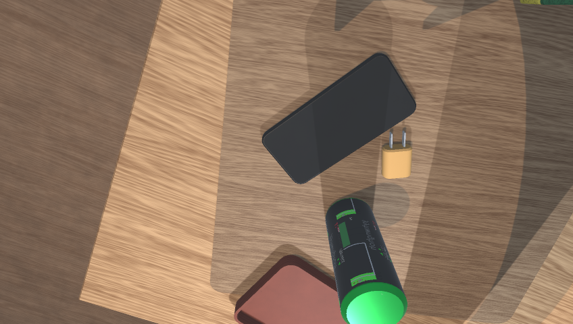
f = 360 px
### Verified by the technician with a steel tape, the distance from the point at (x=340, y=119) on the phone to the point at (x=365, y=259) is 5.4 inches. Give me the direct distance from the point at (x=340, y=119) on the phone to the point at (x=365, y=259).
Straight line: 5.4 inches.

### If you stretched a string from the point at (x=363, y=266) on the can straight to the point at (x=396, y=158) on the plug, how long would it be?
Straight line: 4.8 inches.

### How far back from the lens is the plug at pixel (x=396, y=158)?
14.6 inches from the camera.

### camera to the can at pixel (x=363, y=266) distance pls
Depth: 12 inches.

